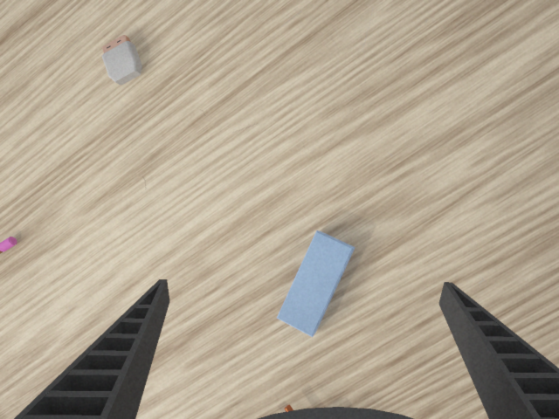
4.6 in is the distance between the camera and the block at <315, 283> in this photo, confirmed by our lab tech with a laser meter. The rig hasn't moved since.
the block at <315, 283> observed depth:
4.6 in
